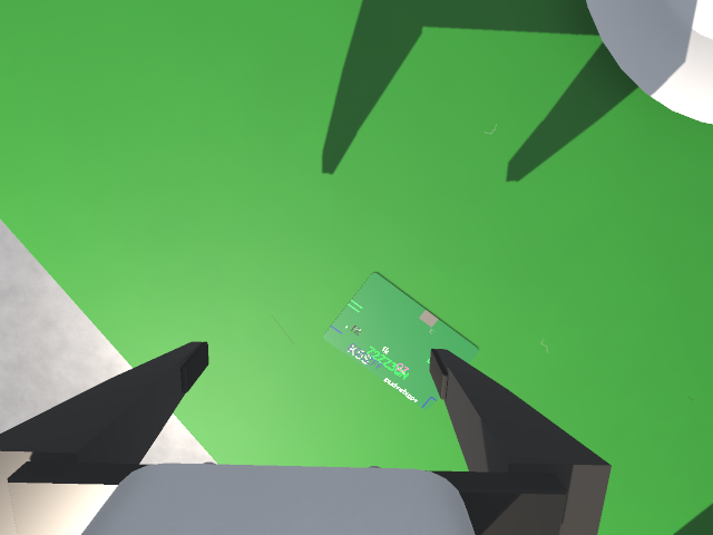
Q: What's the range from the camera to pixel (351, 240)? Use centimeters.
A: Roughly 24 cm from the viewpoint.
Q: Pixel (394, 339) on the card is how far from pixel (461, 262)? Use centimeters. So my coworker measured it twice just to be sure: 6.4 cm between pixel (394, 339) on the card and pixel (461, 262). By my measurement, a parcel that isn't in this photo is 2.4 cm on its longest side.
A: The answer is 6.4 cm.
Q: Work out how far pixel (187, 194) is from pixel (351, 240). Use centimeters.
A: Straight line: 10 cm.
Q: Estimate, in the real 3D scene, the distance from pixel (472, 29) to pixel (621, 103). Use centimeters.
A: It comes to 9.5 cm.
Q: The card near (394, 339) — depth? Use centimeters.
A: Depth: 25.5 cm.
